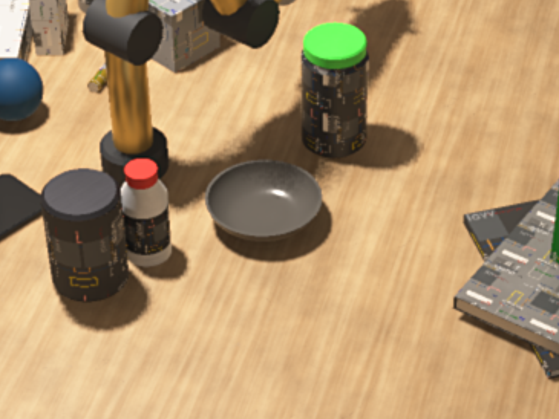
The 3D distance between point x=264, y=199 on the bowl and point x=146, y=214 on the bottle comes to 0.5 feet.
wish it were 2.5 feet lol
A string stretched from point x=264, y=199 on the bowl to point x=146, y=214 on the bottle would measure 0.5 feet.
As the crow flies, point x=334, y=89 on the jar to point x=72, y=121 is 1 foot.
